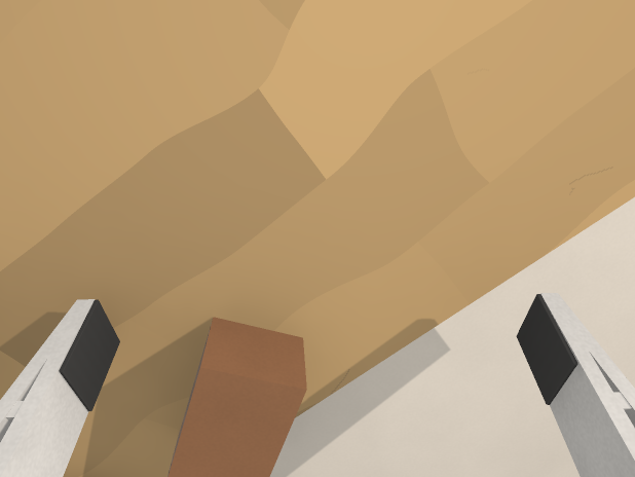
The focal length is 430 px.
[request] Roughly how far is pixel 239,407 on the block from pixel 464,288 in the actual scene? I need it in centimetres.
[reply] Around 6.6 centimetres.
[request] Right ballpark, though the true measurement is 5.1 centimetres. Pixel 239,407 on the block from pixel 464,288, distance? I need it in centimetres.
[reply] 5.1 centimetres.
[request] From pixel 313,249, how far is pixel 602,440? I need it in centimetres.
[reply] Around 5.4 centimetres.
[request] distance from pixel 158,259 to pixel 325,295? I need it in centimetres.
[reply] Around 3.3 centimetres.
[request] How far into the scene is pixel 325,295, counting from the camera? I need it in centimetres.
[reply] Around 8.8 centimetres.
